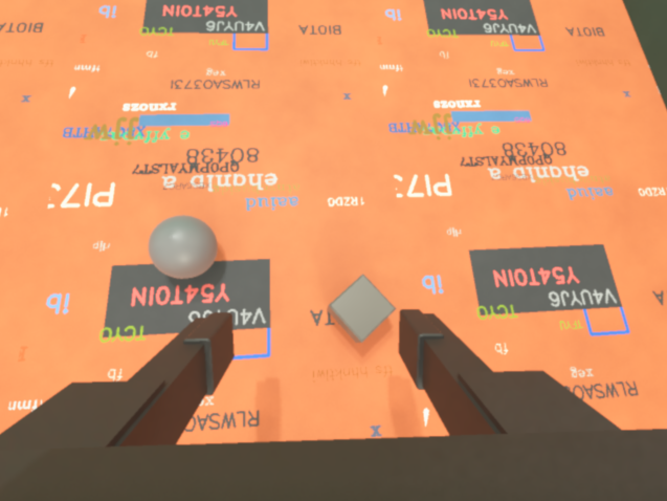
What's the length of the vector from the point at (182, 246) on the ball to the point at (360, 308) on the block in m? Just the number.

0.109

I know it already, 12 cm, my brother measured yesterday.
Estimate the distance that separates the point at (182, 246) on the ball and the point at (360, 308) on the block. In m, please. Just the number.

0.12

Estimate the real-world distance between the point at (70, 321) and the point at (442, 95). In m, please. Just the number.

0.352

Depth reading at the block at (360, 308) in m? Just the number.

0.212

